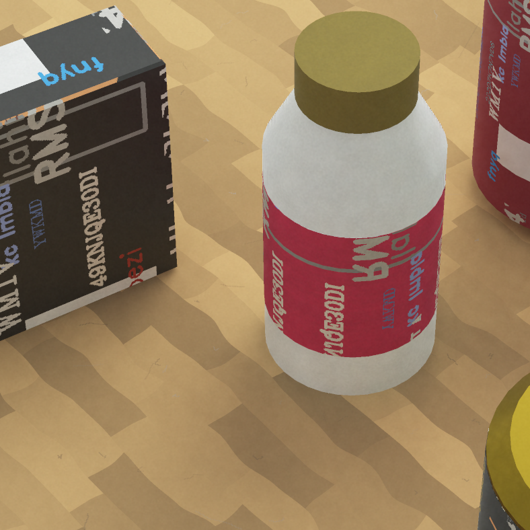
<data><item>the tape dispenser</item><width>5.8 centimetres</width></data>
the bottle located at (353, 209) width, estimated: 4.5 centimetres.
